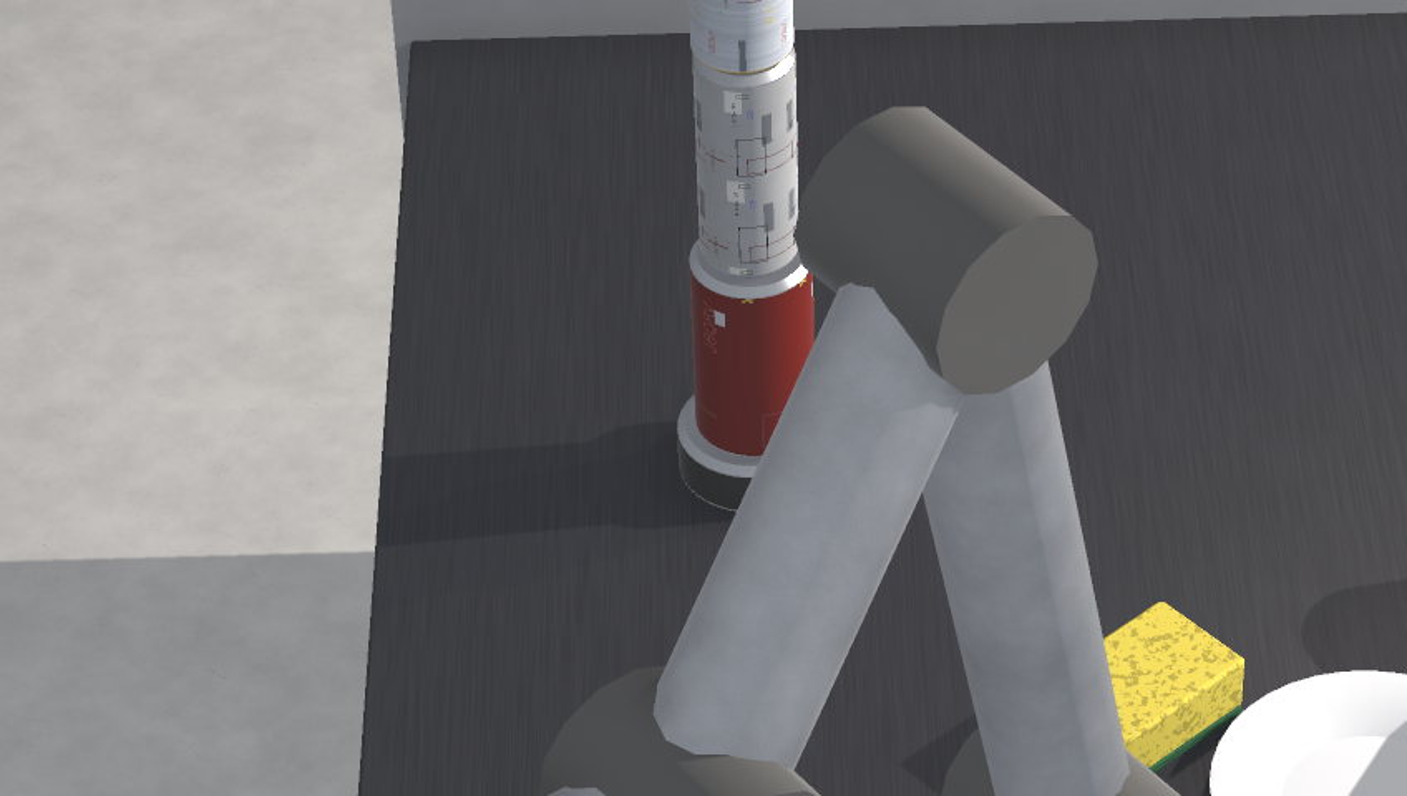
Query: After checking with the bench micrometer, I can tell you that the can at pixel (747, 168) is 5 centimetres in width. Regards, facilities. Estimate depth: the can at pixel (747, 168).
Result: 218 centimetres
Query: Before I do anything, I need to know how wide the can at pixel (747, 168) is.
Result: 5 centimetres
